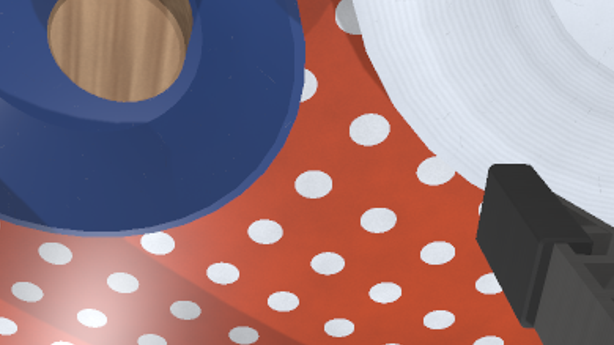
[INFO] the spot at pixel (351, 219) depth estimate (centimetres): 25
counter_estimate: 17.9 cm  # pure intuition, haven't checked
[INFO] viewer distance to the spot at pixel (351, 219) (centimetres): 25
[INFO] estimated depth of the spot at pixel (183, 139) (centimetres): 21
